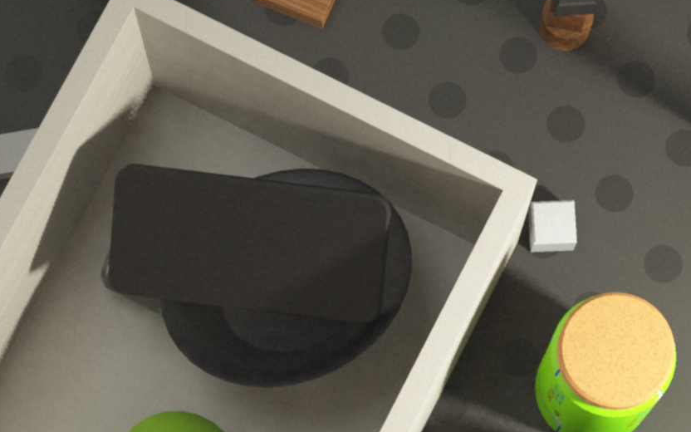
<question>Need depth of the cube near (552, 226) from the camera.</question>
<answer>Approx. 5.3 feet.</answer>
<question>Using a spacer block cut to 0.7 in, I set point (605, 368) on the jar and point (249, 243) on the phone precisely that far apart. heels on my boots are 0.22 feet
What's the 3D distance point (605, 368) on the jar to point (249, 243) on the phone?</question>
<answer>That 0.7 in doesn't fit this picture. I'd estimate 0.7 feet.</answer>
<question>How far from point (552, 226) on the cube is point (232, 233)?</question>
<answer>Approx. 0.7 feet.</answer>
